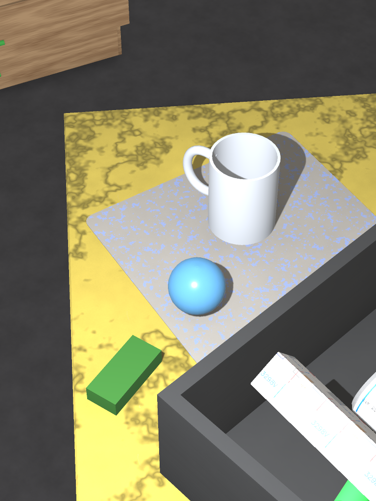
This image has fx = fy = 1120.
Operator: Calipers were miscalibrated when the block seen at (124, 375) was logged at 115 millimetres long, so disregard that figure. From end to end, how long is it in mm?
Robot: 77
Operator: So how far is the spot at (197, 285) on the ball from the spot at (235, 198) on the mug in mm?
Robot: 109
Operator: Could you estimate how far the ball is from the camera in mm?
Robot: 1064
